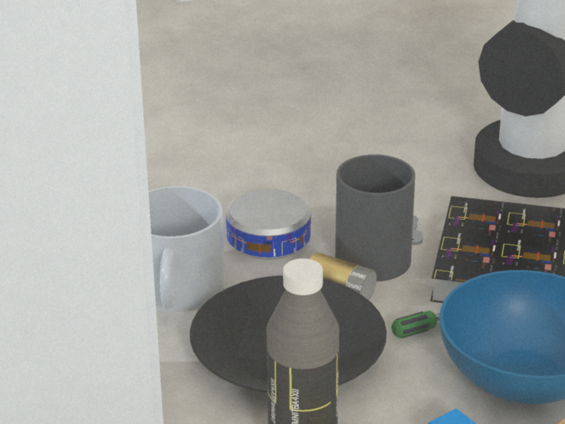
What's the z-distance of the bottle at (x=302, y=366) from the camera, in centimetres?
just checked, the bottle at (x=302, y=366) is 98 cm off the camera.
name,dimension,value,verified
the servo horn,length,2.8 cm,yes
The answer is 98 cm.

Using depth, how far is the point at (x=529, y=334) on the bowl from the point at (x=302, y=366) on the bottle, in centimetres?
Straight line: 25.4 cm.

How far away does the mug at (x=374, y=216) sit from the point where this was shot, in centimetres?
119.9 cm from the camera.

